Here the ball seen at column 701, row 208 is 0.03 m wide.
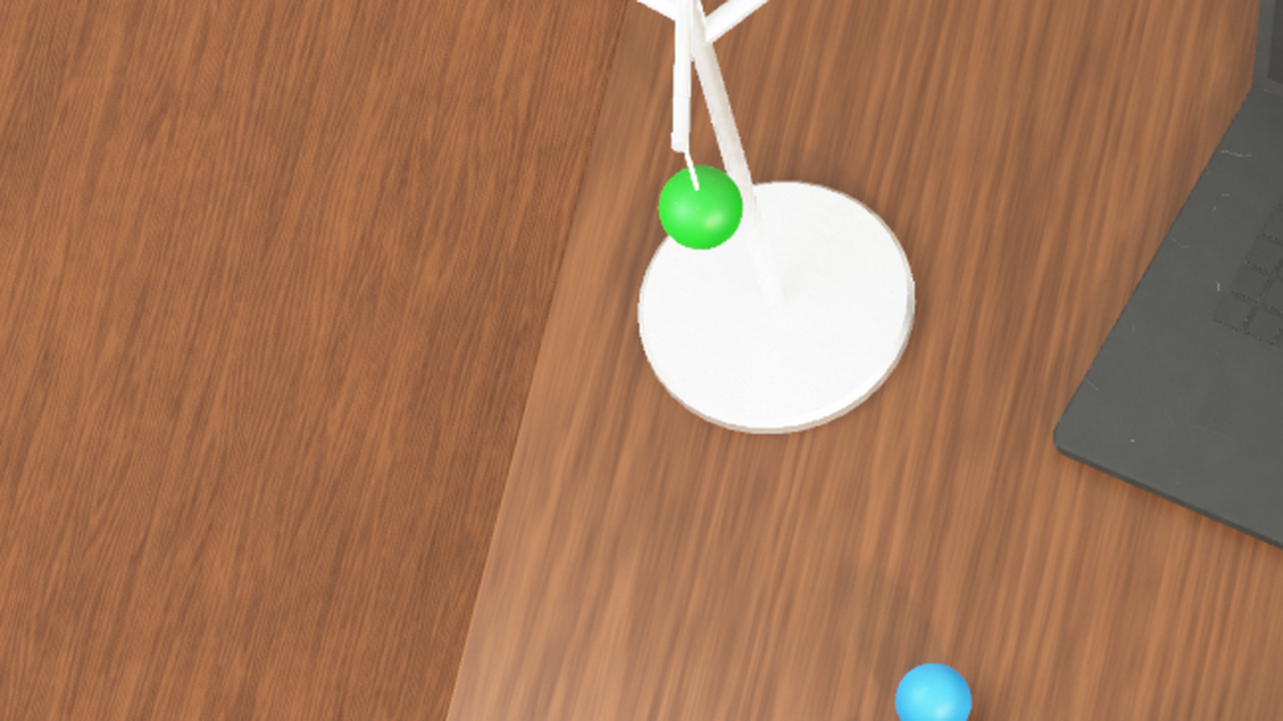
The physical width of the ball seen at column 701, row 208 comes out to 0.03 m.
